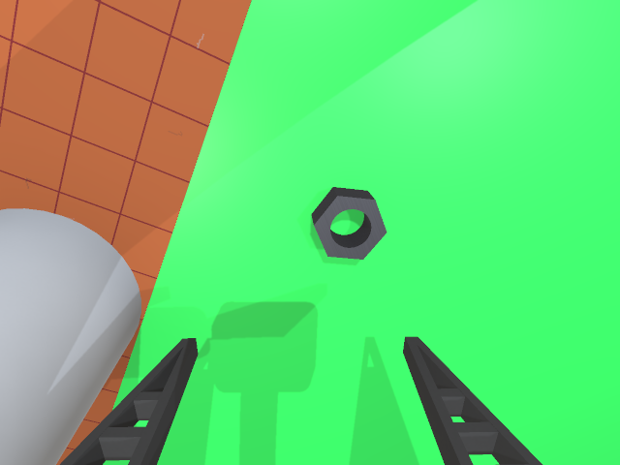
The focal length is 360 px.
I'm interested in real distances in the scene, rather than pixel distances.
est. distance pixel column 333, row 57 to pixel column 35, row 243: 12 centimeters.
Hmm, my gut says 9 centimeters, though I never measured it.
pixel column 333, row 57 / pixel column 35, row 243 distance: 12 centimeters.
